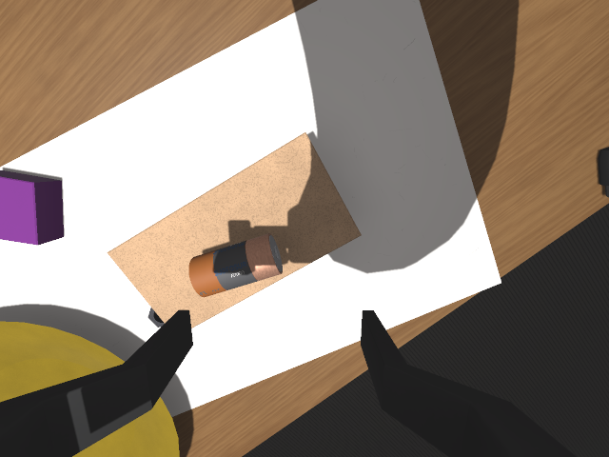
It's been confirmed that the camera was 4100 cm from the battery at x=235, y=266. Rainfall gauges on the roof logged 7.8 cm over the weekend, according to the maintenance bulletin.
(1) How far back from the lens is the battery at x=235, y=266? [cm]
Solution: It looks closer to 14.8 cm, so I'd double-check that 4100 cm.
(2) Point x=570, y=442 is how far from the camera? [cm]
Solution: 118 cm from the camera.
